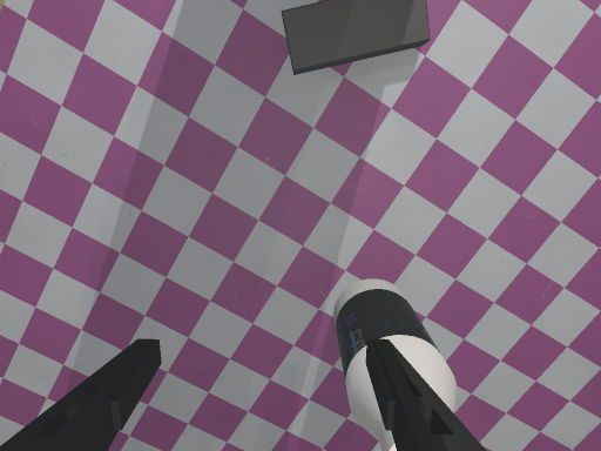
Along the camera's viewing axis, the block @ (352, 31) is 6.8 inches out.
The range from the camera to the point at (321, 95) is 7.6 inches.
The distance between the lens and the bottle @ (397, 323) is 6.7 inches.
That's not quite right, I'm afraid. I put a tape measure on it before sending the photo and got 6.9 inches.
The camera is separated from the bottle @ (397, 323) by 6.9 inches.
